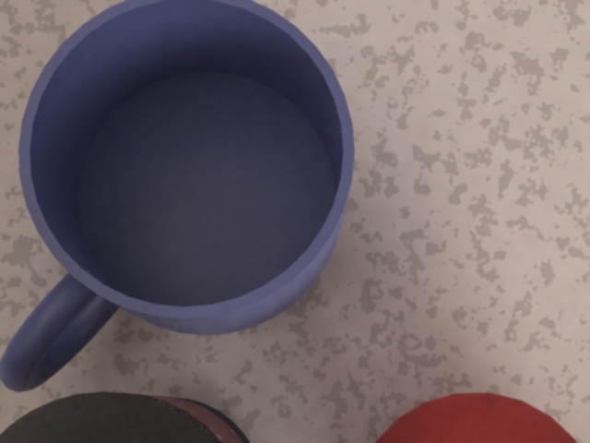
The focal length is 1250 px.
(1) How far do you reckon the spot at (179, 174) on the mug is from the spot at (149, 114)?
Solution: 22 millimetres.
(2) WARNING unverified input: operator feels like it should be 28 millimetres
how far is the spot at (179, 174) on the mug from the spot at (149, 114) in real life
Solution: 22 millimetres.
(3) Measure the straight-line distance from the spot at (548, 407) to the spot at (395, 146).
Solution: 97 millimetres.
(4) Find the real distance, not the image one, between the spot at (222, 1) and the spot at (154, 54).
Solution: 51 millimetres.
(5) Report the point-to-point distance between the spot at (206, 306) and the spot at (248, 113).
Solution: 101 millimetres.
